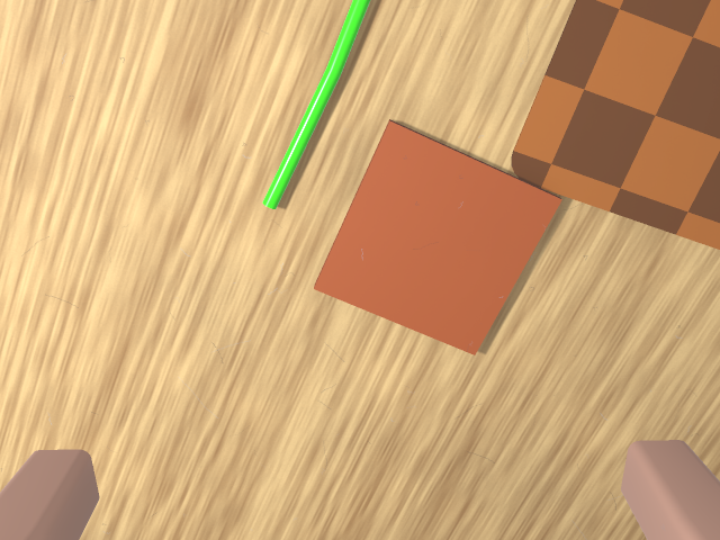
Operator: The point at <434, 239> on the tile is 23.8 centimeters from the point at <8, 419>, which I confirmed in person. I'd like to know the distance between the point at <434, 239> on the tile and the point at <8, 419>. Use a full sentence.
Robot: The segment joining the point at <434, 239> on the tile and the point at <8, 419> has a length of 23.8 centimeters.
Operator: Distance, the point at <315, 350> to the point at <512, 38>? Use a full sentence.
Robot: The direct distance between the point at <315, 350> and the point at <512, 38> works out to 17.1 centimeters.
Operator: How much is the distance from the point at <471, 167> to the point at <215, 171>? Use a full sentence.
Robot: Taking depth into account, the point at <471, 167> and the point at <215, 171> are 11.5 centimeters apart.
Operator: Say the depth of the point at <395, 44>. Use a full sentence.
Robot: The point at <395, 44> sits 28.9 centimeters from the camera.
